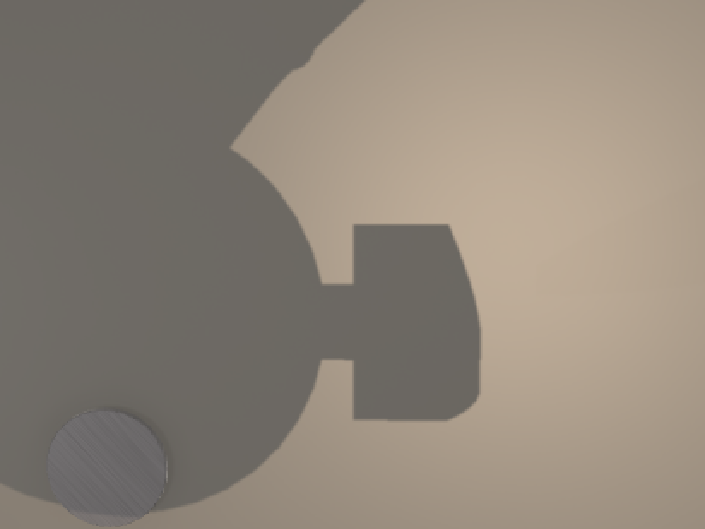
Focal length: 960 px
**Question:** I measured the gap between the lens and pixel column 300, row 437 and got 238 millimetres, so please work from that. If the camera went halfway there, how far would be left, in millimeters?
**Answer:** 119 millimetres

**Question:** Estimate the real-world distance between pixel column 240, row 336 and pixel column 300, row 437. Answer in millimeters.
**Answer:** 29 millimetres

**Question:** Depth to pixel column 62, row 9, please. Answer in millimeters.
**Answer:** 226 millimetres

